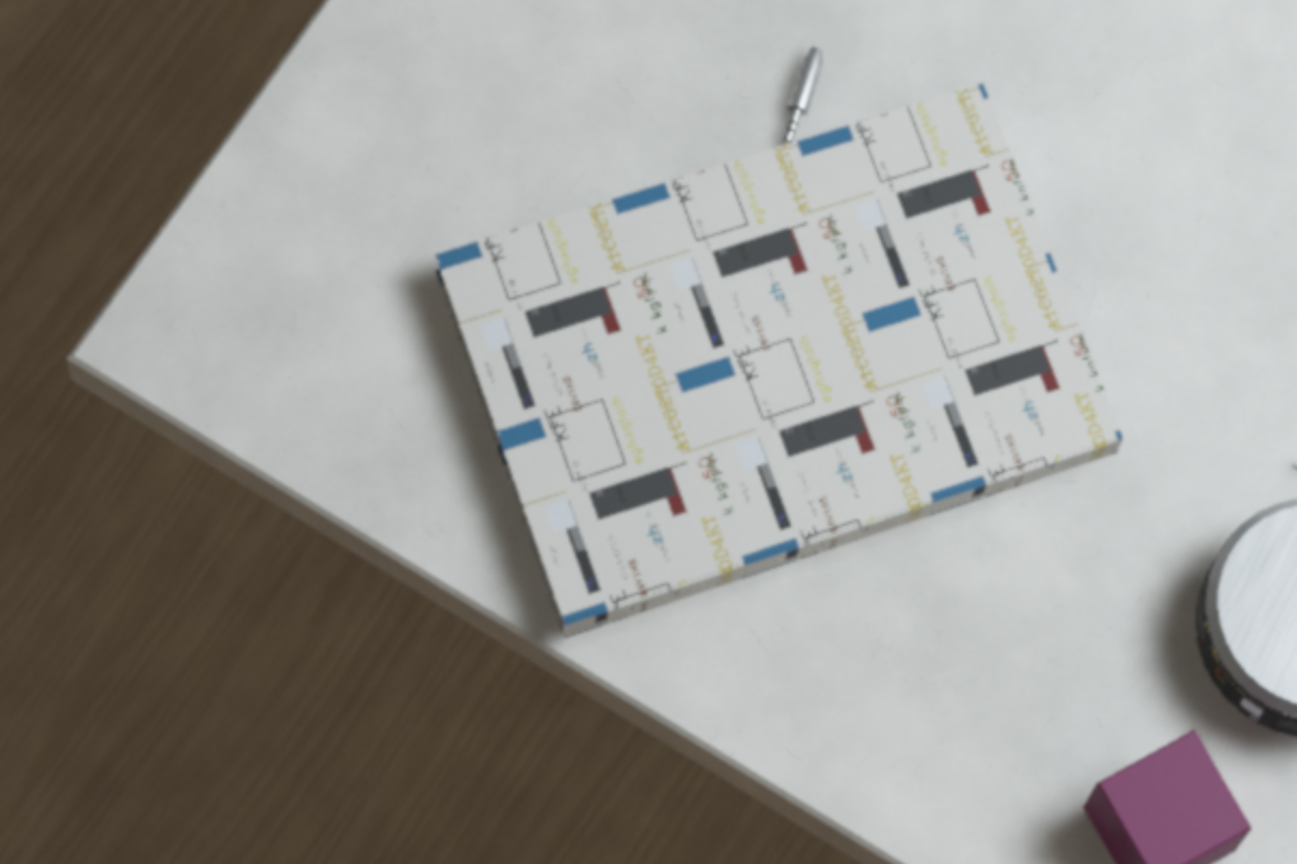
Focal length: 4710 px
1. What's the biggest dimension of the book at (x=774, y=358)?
0.22 m
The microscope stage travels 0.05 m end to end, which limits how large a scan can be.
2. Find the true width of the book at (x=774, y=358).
0.15 m
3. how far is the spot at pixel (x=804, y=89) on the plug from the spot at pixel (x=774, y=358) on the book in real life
0.11 m
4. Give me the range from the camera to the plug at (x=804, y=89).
1.82 m
